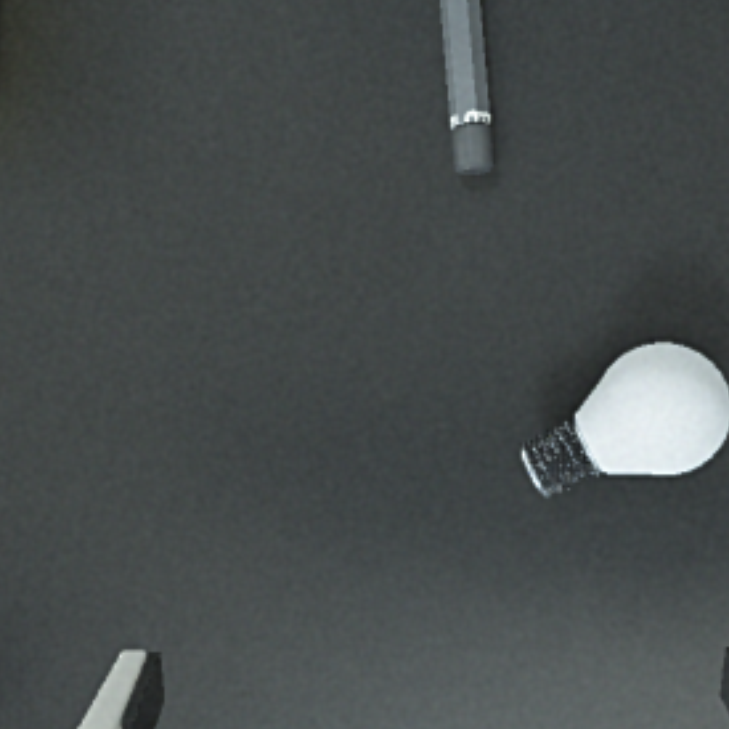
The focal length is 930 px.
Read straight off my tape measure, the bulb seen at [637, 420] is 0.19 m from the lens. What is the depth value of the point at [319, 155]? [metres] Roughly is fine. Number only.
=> 0.24
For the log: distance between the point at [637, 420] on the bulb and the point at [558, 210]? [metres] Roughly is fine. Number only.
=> 0.06
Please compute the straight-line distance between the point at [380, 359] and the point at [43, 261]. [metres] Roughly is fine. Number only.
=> 0.1
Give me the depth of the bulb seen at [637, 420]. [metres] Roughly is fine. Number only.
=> 0.19
